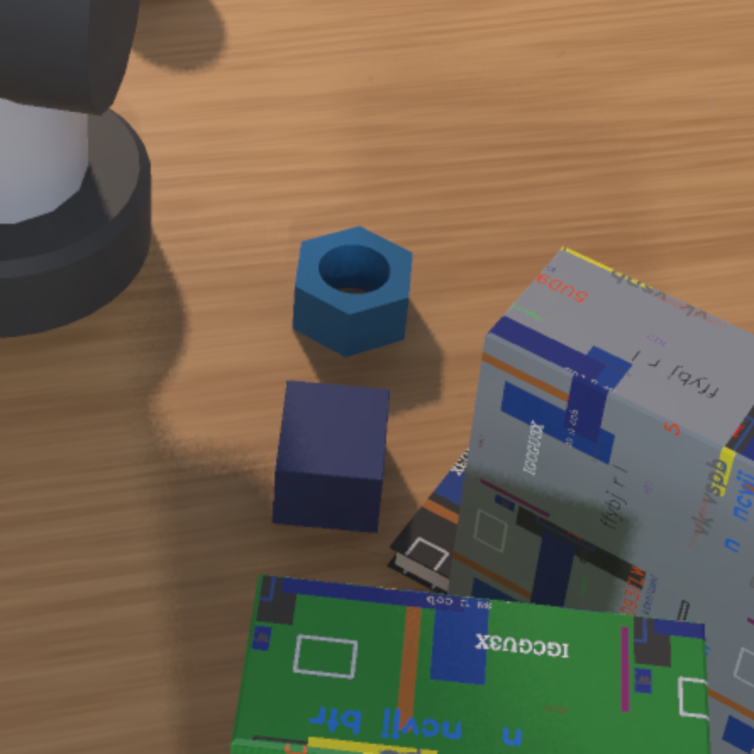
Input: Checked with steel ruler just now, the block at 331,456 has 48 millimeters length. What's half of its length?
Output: Going by the figure you gave, it's 24 millimeters.
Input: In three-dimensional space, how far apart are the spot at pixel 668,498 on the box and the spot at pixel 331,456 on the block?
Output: I get 199 millimeters.
